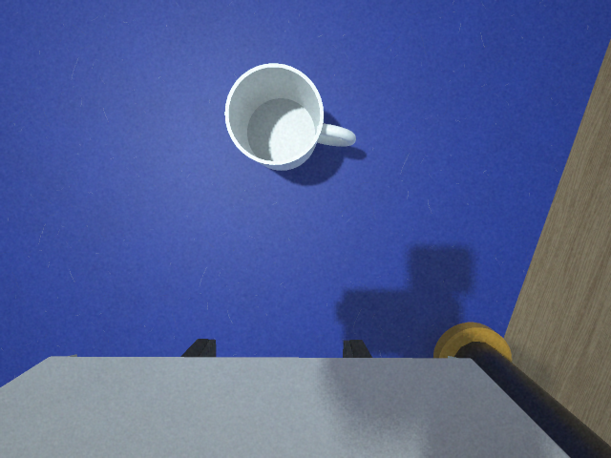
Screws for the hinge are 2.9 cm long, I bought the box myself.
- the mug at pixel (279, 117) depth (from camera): 41 cm
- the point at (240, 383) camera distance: 6.7 cm
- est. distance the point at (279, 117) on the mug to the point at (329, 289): 21.2 cm
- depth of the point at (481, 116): 41.7 cm
